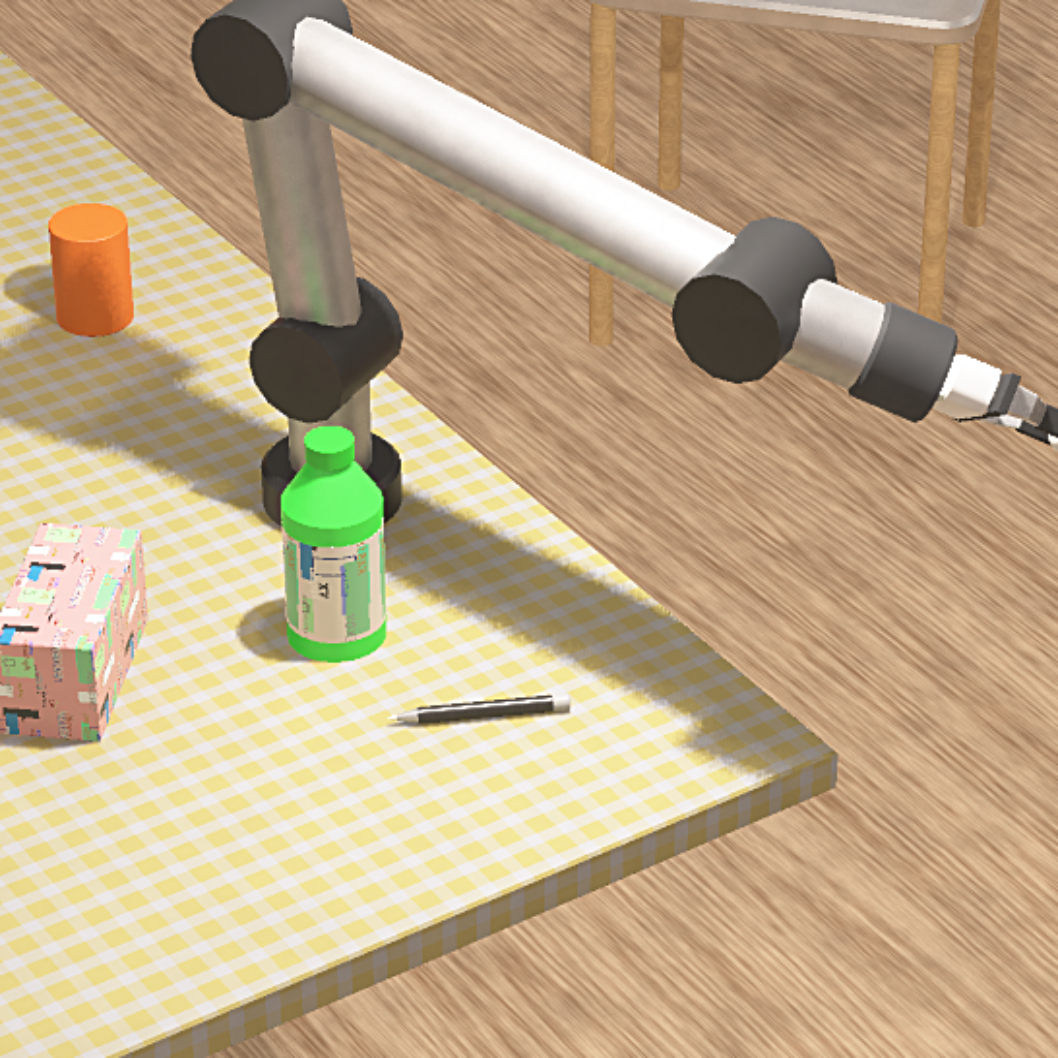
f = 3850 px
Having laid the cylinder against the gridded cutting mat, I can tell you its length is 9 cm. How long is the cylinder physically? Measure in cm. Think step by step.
True span = 9.0 cm (given)
No estimate is needed, so the answer is 9.0 cm.
